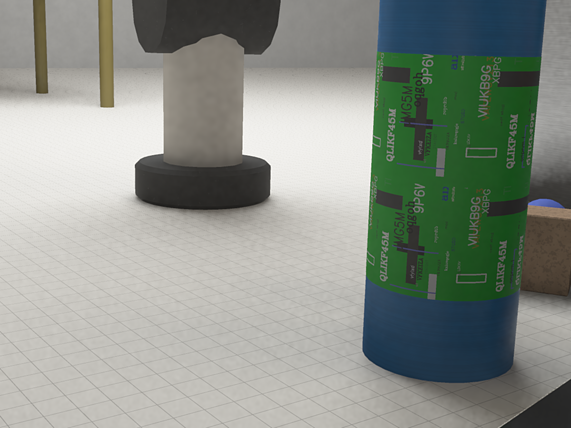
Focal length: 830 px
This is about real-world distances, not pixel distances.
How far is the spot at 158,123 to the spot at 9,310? 974 millimetres
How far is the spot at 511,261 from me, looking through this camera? 384 millimetres
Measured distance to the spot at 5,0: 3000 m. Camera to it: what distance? It looks closer to 3038 millimetres, so I'd double-check that 3000 m.
